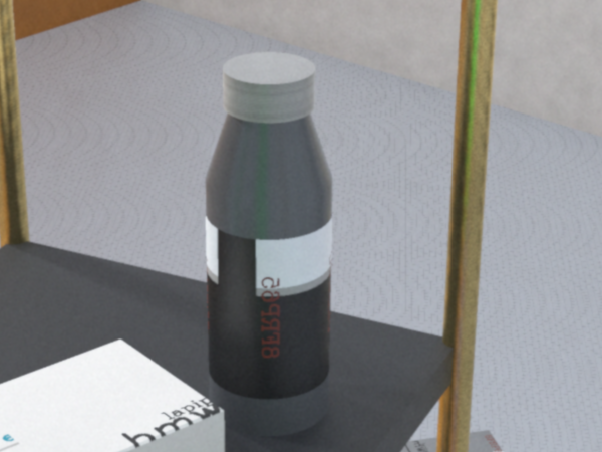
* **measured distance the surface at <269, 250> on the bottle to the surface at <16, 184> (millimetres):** 189
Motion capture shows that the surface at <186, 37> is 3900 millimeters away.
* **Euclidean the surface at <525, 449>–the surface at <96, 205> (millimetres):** 1075
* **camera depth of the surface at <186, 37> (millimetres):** 3900
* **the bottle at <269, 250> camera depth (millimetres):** 532
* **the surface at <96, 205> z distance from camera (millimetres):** 3042
